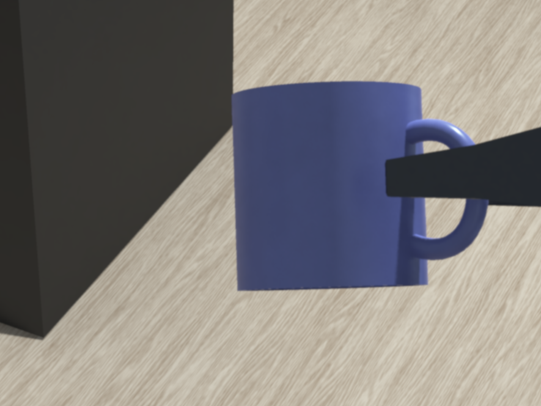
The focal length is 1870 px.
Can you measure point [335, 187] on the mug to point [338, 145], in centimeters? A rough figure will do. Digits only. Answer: 2
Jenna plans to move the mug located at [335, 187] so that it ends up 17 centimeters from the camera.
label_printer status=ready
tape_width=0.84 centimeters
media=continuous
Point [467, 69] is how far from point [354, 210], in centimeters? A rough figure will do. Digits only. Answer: 174
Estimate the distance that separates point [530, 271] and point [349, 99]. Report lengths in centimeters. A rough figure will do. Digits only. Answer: 140
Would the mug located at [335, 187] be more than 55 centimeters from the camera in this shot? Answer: Yes.
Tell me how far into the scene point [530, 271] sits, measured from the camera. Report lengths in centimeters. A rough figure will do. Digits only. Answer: 219
